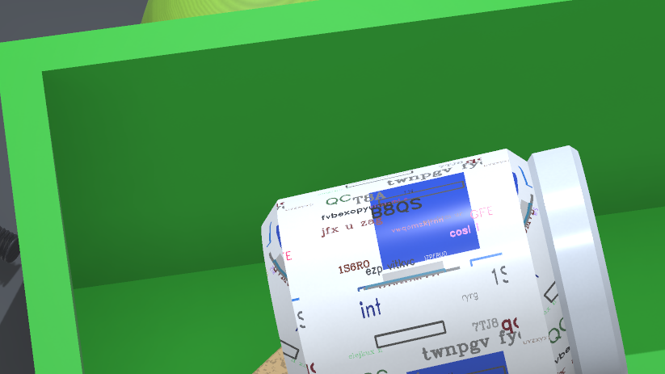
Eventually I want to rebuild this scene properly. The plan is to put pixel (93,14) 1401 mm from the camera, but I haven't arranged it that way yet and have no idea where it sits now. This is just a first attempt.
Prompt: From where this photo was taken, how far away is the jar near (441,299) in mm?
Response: About 947 mm

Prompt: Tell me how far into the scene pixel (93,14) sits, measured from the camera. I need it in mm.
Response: About 1192 mm

